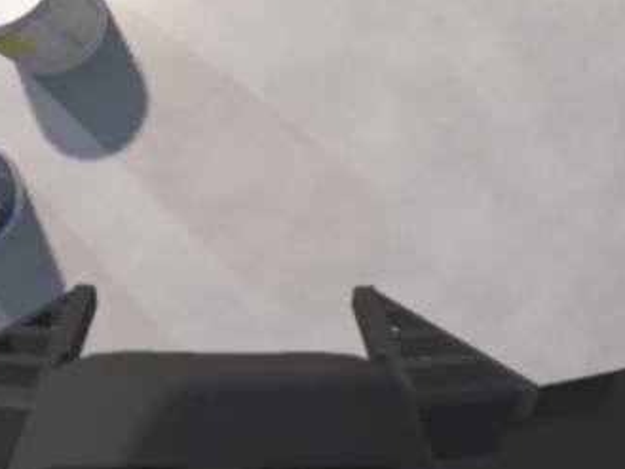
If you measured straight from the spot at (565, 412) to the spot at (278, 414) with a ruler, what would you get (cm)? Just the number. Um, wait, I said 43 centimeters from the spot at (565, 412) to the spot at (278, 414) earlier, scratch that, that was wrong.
161.5

